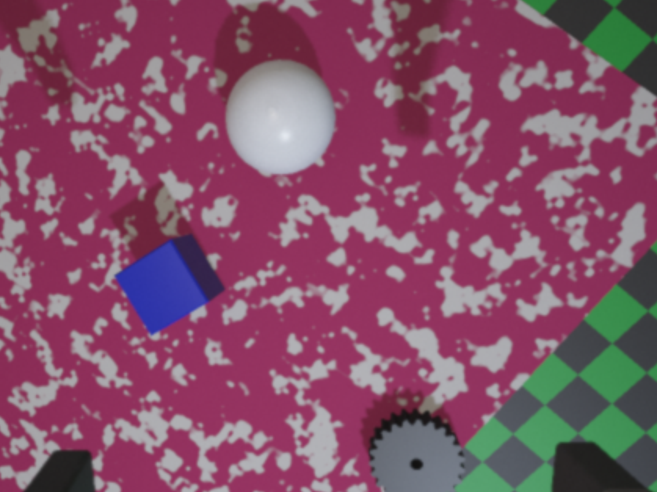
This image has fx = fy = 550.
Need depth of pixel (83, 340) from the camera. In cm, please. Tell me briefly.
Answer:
The distance between the lens and pixel (83, 340) is 25.4 centimeters.
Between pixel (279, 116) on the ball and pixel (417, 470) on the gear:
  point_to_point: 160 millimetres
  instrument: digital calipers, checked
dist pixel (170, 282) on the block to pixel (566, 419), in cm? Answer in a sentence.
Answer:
The straight-line distance between pixel (170, 282) on the block and pixel (566, 419) is 18.1 centimeters.
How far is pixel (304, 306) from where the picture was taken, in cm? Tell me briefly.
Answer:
The camera depth at pixel (304, 306) is 24.8 centimeters.
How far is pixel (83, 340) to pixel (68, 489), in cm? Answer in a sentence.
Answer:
A string stretched from pixel (83, 340) to pixel (68, 489) would measure 16.2 centimeters.
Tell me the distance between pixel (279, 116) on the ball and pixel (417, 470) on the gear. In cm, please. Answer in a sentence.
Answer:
Taking depth into account, pixel (279, 116) on the ball and pixel (417, 470) on the gear are 16 centimeters apart.
